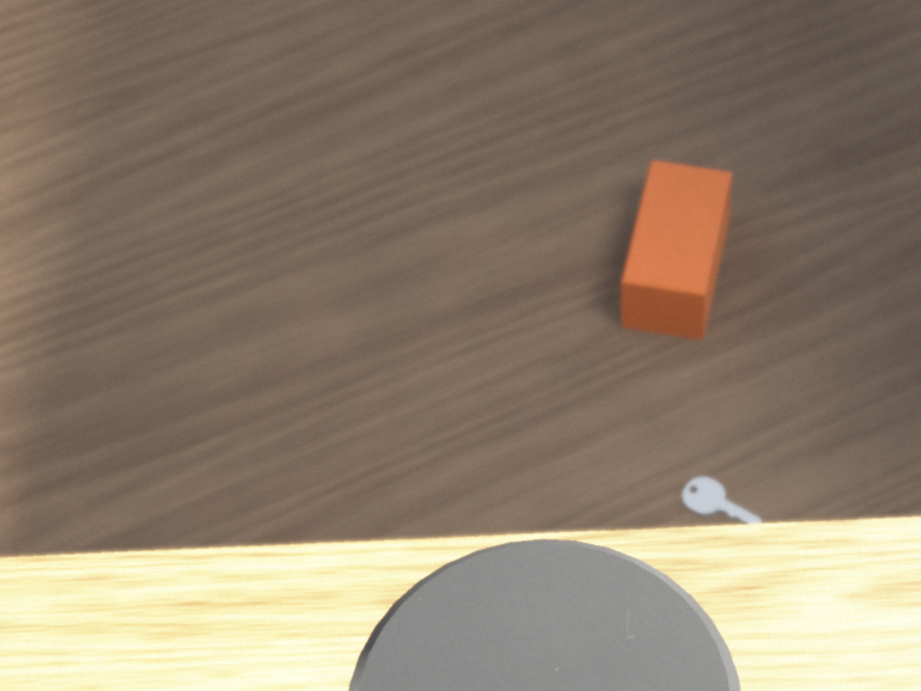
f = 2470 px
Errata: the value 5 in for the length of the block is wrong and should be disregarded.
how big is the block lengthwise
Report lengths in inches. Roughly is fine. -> 3 in
